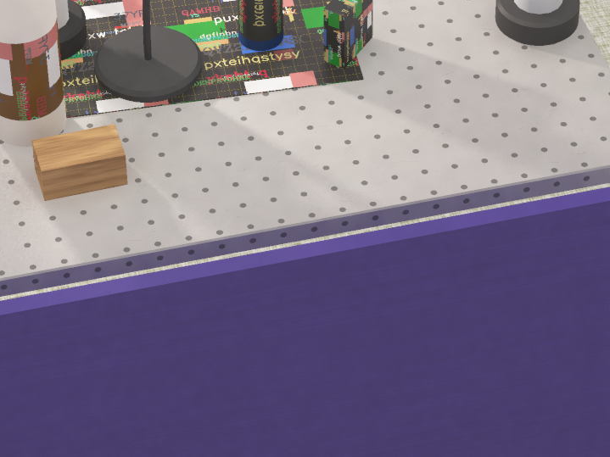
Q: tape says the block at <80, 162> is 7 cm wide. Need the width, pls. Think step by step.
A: Real span = 7.0 cm (from the question)
There's nothing to calculate: the width is 7.0 cm.
